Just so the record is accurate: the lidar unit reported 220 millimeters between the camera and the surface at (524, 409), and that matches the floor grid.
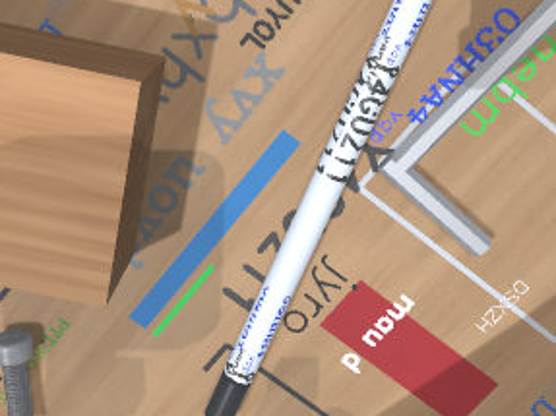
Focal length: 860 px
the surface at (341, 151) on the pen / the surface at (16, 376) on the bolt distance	99 millimeters
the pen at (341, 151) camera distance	191 millimeters
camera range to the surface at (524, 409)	220 millimeters
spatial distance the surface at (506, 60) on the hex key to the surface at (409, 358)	79 millimeters
